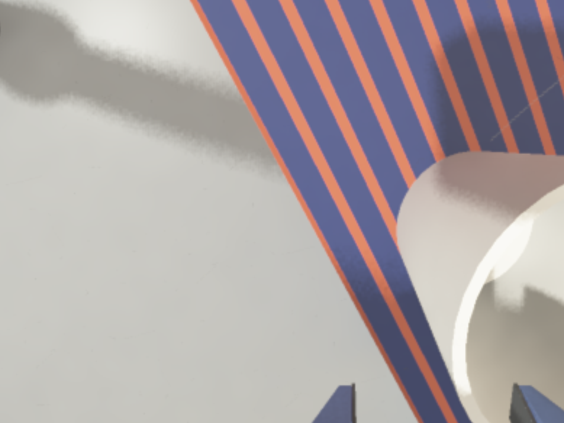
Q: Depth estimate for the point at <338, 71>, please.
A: about 0.173 m
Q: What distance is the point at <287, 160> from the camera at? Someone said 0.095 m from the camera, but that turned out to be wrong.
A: about 0.179 m
